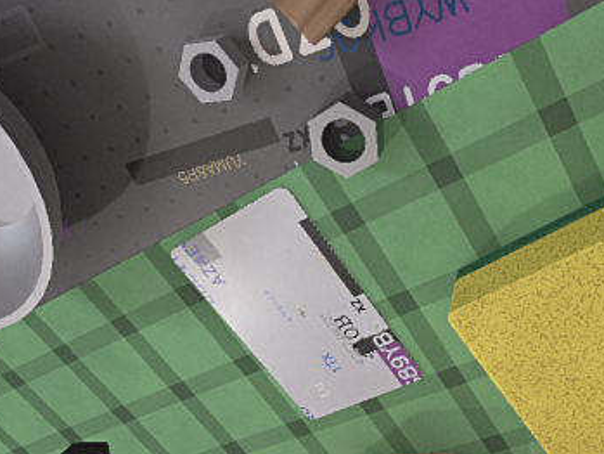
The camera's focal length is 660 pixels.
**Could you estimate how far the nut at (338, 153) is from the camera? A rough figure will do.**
Roughly 20 cm.

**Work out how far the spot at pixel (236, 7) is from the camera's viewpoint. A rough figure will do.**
Roughly 19 cm.

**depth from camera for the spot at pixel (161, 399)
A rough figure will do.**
Roughly 28 cm.

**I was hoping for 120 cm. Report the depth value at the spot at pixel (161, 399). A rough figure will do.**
Roughly 28 cm.

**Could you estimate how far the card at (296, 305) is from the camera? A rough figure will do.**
Roughly 23 cm.

